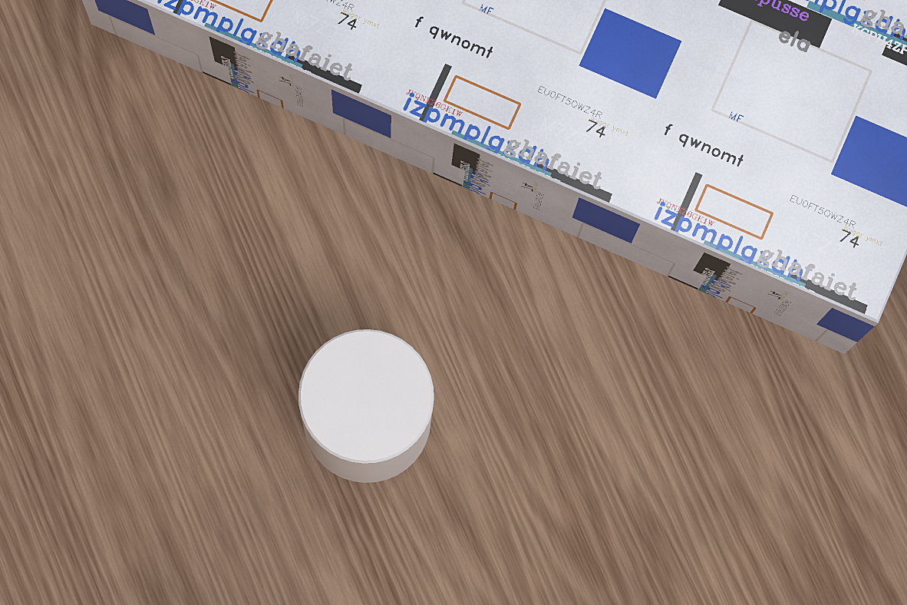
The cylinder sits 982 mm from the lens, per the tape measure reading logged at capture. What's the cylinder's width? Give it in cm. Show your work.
Distance ≈ 98.2 cm (given)
Edges: (299, 406), (433, 406)
Apparent span = 433 - 299 = 134 px
Focal length ≈ 2290 px
Real span = distance * apparent span / focal length = 98.2 * 134 / 2290 = 5.7 cm
